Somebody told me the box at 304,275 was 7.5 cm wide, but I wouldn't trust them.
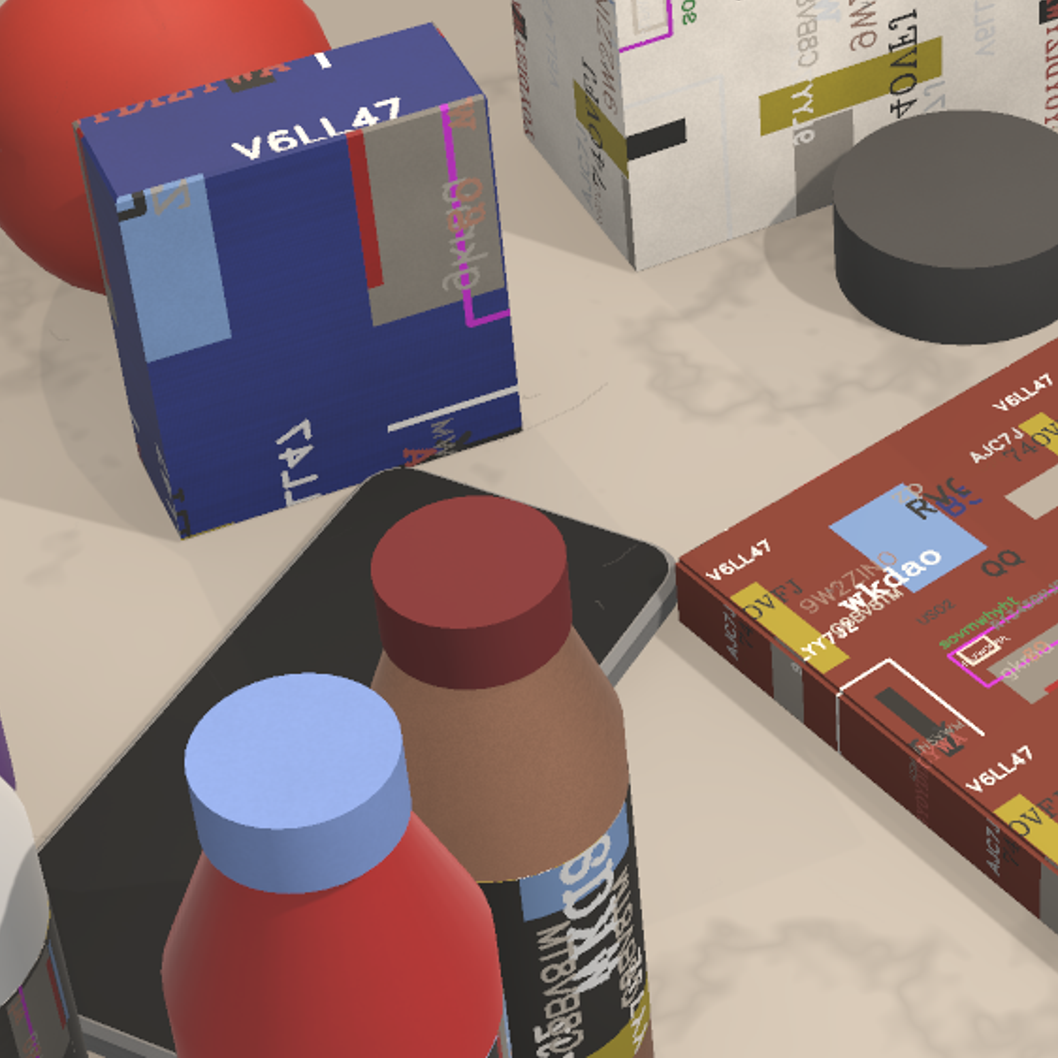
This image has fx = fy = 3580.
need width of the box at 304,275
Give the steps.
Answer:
Depth: about 71.7 cm
Edge pixels: (115, 334), (499, 227)
Size in pixels = sqrt((499 - 115)^2 + (334 - 227)^2) = 399 px
Physical size = depth * size in pixels / focal length = 71.7 * 399 / 3580 = 8.0 cm
